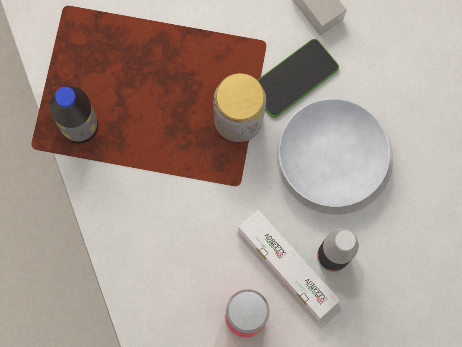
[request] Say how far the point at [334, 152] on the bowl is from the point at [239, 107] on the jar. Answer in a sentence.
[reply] I'd say 0.21 m.
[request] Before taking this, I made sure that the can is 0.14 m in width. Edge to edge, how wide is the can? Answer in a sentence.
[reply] No need to estimate: it's 0.14 m.
